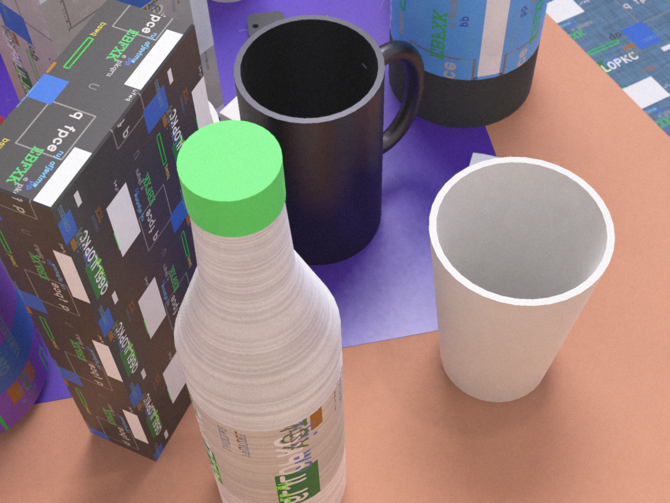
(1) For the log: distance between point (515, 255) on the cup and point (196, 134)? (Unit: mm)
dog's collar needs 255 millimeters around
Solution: 236 millimeters
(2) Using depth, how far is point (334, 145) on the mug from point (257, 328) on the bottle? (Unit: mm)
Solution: 160 millimeters
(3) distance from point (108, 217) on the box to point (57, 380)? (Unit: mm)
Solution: 181 millimeters
